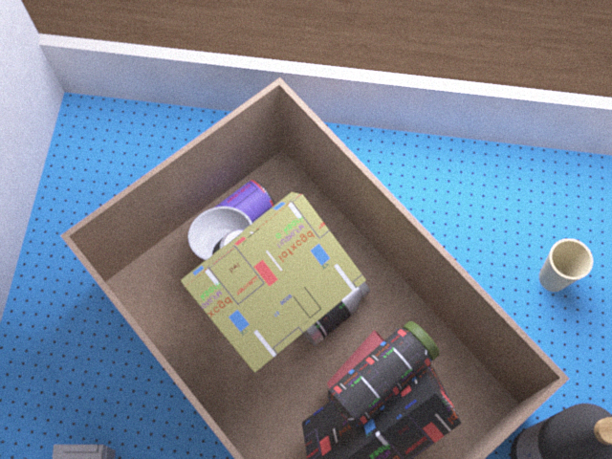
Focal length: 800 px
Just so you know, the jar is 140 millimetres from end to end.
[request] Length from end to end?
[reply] 140 millimetres
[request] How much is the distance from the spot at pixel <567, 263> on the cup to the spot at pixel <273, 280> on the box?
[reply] around 467 millimetres
